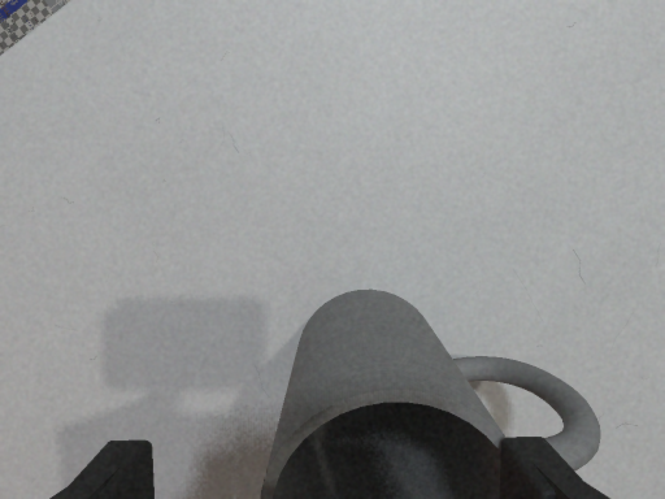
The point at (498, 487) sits 126 millimetres from the camera.
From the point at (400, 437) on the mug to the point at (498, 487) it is 76 millimetres.
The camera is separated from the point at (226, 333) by 216 millimetres.
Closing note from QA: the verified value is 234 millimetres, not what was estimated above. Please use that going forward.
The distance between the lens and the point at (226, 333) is 234 millimetres.
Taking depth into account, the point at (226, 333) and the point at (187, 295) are 28 millimetres apart.
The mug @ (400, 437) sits 214 millimetres from the camera.
